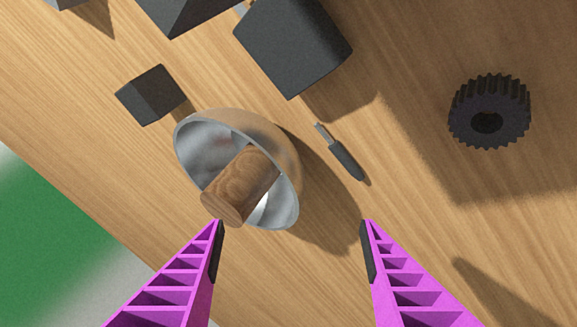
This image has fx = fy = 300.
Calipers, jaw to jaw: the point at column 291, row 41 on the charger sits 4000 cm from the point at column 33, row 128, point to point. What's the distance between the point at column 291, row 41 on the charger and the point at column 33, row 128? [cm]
I think there's been a mix-up: it looks like 58.6 cm, not 4000 cm.
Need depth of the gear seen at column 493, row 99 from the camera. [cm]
11.7 cm.
